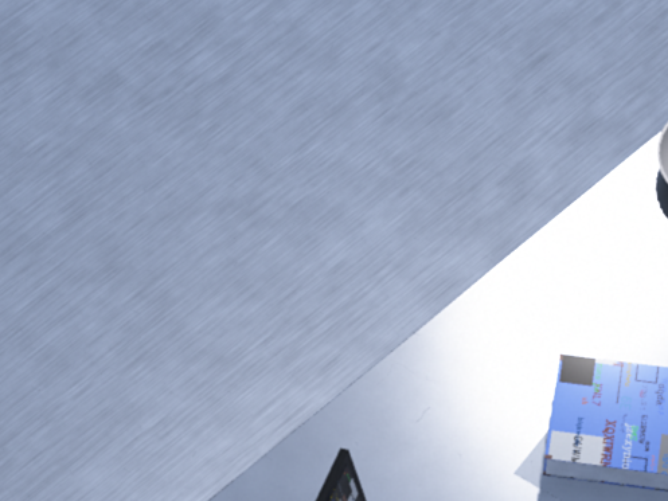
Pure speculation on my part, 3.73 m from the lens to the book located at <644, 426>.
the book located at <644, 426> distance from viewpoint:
3.53 m
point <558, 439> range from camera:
3.52 m
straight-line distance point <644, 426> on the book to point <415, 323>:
0.91 m
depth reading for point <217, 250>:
4.48 m
